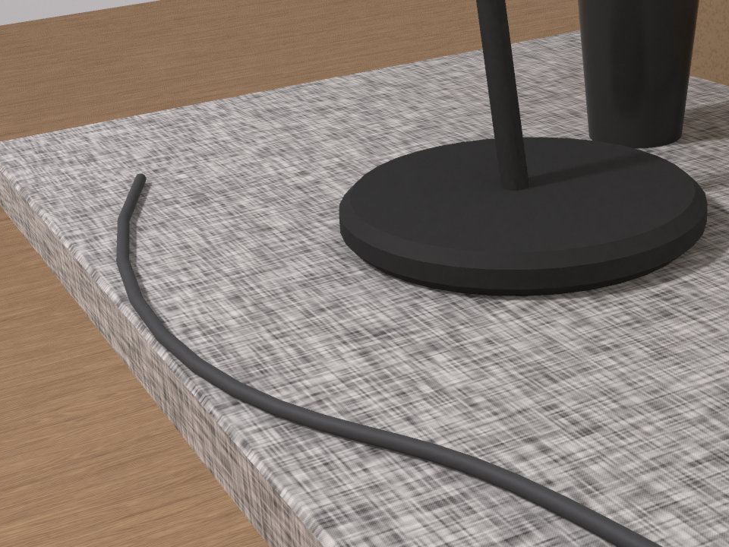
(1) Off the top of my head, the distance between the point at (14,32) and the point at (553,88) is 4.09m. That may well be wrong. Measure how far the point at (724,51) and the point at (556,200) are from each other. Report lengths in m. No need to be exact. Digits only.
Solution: 0.26
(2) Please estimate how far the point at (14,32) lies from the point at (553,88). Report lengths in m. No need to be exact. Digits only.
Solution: 4.14
